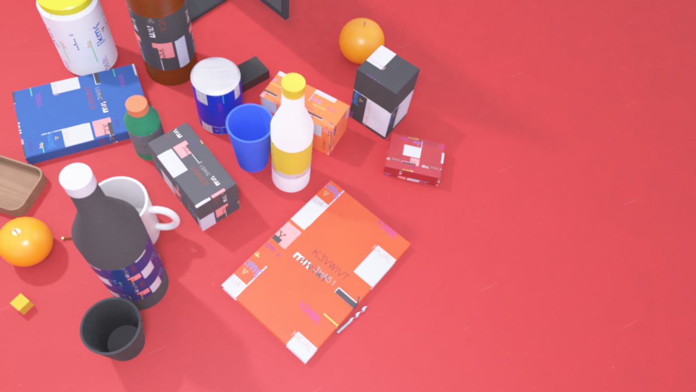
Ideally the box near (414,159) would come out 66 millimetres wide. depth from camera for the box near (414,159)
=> 942 millimetres
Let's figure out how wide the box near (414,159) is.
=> 91 millimetres
